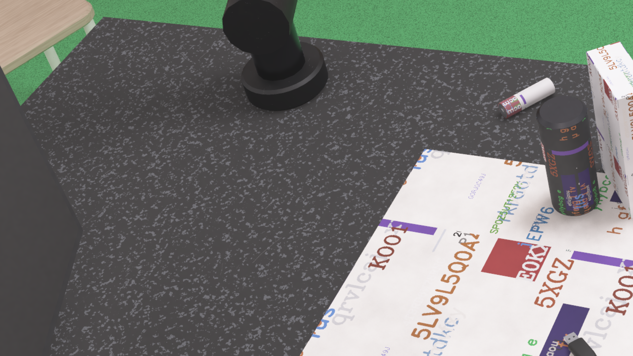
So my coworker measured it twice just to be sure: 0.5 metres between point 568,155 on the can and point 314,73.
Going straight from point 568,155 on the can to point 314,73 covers 0.5 metres.
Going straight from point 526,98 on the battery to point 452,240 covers 0.3 metres.
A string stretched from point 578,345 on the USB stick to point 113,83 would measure 1 metre.
